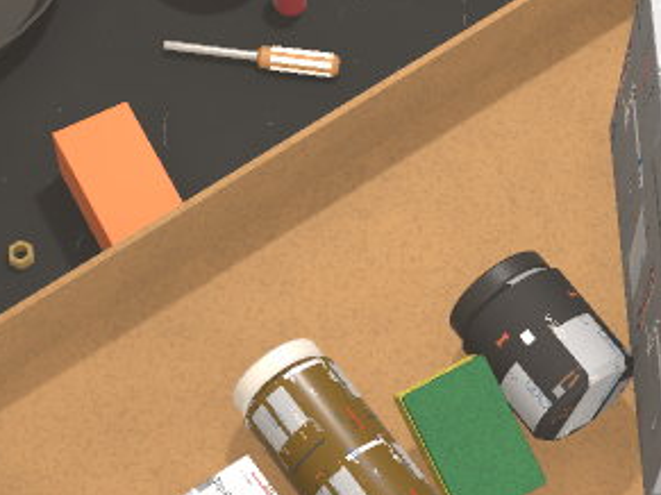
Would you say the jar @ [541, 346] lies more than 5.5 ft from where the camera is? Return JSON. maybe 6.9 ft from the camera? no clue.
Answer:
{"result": false}
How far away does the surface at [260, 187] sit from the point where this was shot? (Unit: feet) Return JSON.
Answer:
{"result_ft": 4.9}
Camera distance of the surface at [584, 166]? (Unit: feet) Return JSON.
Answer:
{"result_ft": 5.1}
